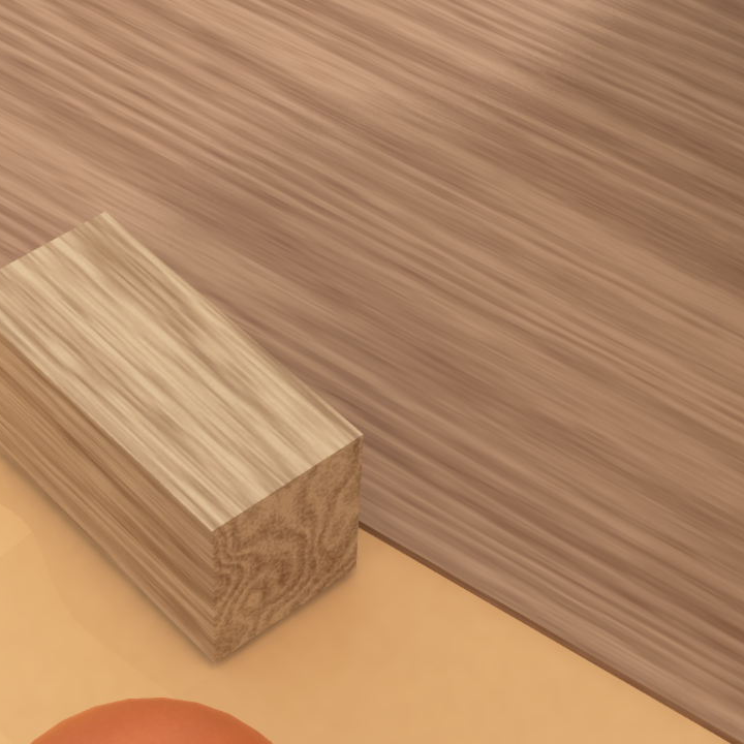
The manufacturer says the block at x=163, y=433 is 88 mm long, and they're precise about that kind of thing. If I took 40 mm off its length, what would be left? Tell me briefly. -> That would be 48 mm.
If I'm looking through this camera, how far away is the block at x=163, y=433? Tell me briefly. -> The camera is separated from the block at x=163, y=433 by 423 mm.
